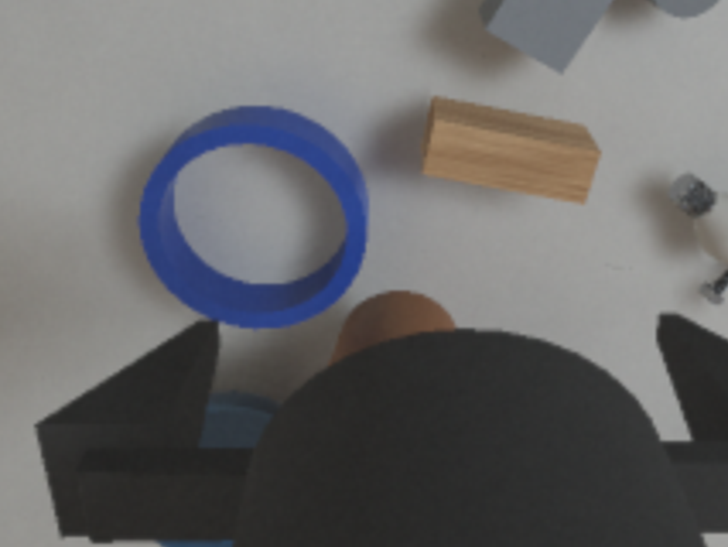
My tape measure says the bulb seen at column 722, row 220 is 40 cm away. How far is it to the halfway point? 20 cm
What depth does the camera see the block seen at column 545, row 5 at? 34.3 cm
